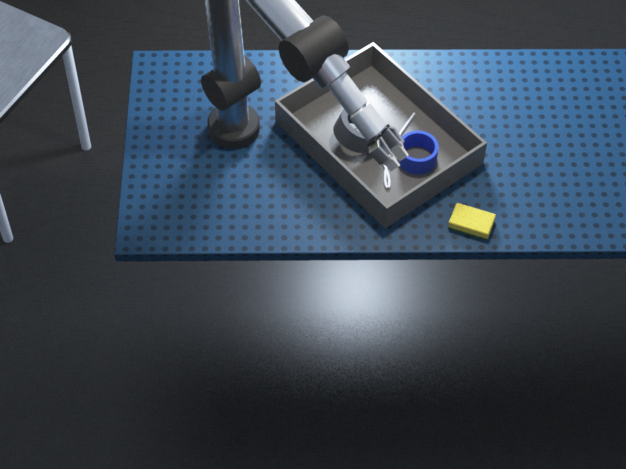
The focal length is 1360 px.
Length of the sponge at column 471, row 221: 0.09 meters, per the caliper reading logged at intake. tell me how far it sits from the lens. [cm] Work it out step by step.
True span ~ 9.0 cm (your figure)
Edge pixels: (452, 215), (491, 227)
Apparent span = sqrt((491 - 452)**2 + (227 - 215)**2) = 41 px
Distance = focal length * true span / apparent span = 1360 * 9.0 / 41 = 298.5 cm
